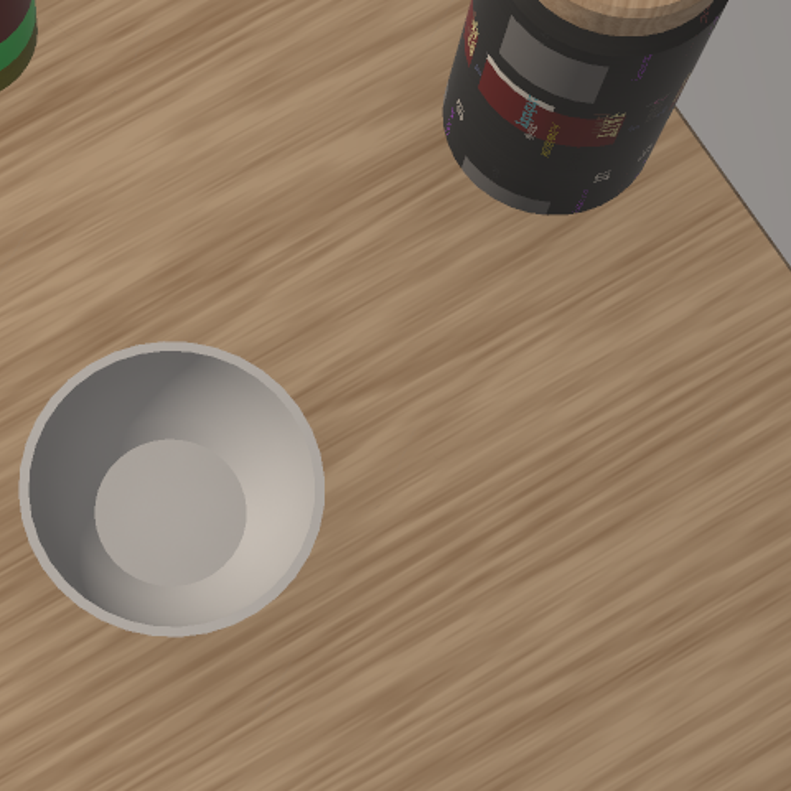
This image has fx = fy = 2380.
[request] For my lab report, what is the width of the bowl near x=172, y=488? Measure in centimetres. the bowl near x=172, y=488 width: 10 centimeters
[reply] 10 centimeters
